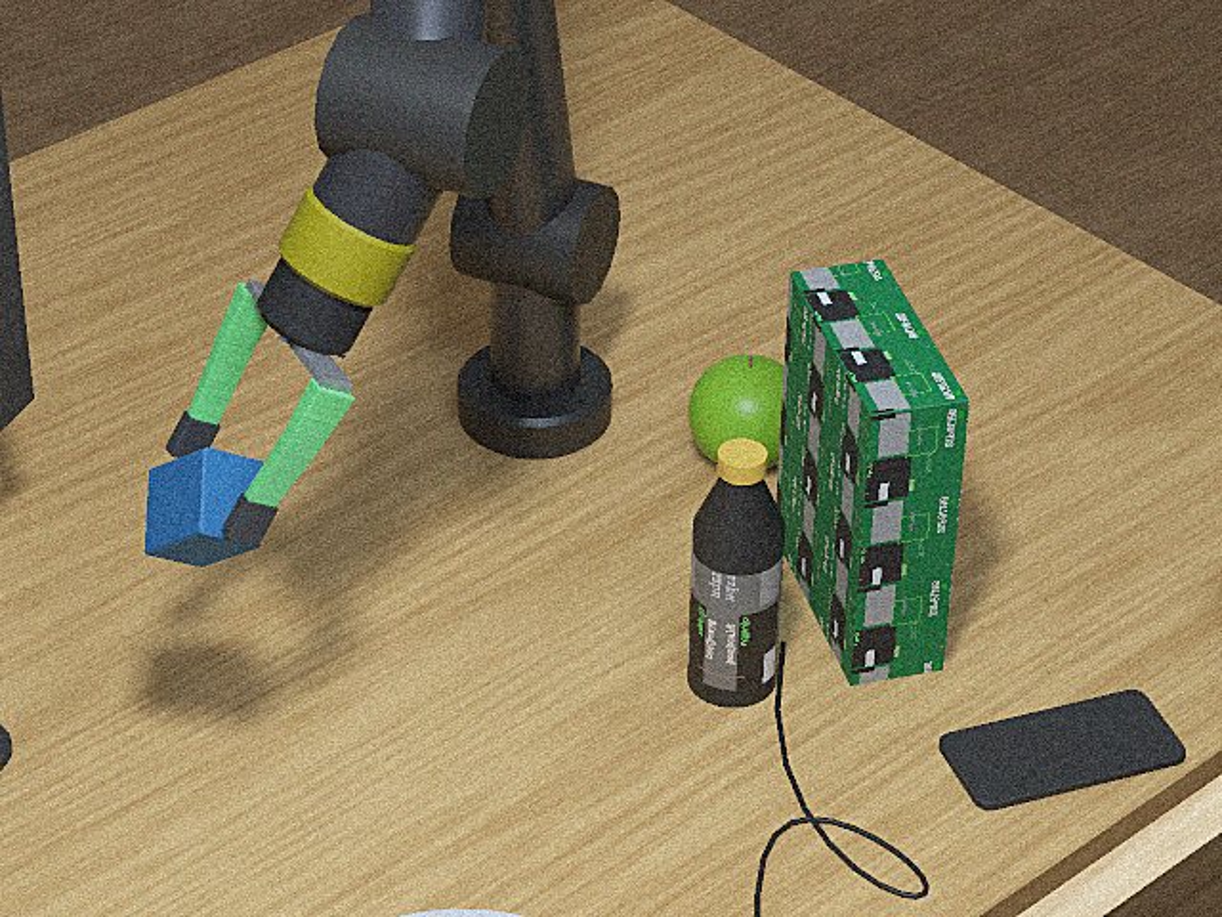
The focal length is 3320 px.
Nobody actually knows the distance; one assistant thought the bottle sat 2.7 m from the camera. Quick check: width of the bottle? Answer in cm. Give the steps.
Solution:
Distance ≈ 205.2 cm
Edges: (692, 572), (782, 575)
Size in pixels = √((782 − 692)² + (575 − 572)²) = 90 px
Actual size = distance × size in pixels ÷ focal length = 205.2 × 90 ÷ 3320 = 5.6 cm
